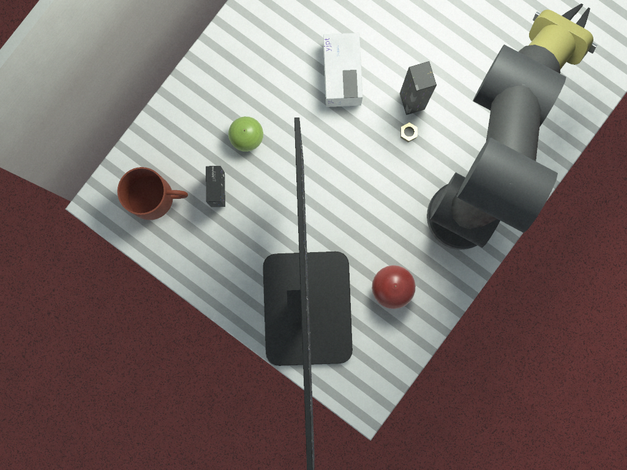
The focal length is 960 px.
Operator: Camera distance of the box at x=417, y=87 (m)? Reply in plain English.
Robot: Around 1.72 m.
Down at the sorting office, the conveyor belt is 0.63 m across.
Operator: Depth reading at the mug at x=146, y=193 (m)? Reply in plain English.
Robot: It's roughly 1.9 m from the lens.
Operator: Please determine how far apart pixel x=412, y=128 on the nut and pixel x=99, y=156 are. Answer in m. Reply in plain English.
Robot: About 0.88 m, straight-line.
